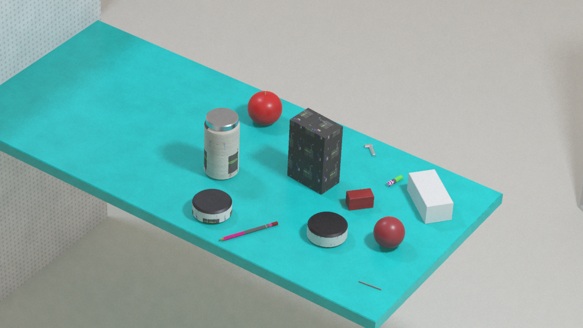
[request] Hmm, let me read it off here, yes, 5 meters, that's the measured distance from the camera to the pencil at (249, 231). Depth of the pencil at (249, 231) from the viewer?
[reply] 5 meters
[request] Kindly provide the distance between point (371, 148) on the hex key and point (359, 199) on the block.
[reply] about 0.29 meters
